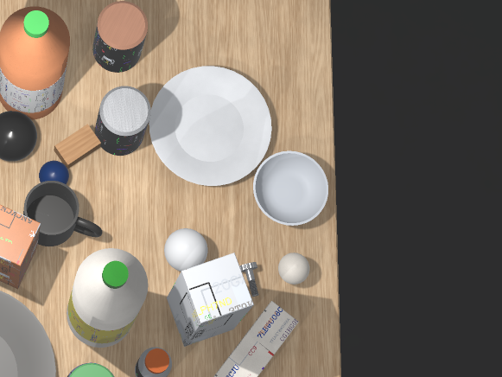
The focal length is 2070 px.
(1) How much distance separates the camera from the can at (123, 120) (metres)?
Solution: Approximately 2.65 m
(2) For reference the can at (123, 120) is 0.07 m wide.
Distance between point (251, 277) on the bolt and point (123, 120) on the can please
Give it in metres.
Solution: Approximately 0.3 m
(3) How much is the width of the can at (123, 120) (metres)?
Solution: 0.07 m
